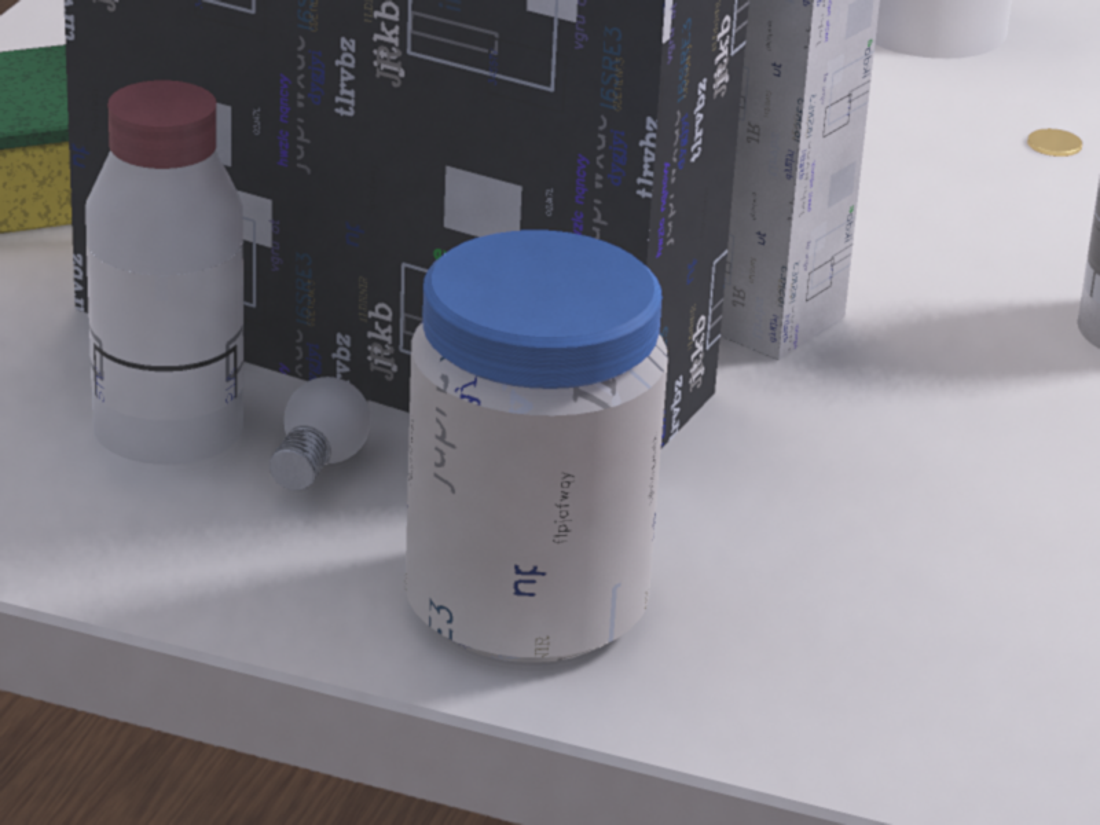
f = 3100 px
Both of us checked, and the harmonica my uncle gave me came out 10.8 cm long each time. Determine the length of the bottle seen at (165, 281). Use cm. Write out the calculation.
Distance ≈ 88.6 cm
Opposite edges: (160, 81), (170, 463)
Size in the image = √((170 − 160)² + (463 − 81)²) = 382 px
Physical size = distance × size in the image / focal length = 88.6 × 382 / 3100 = 10.9 cm
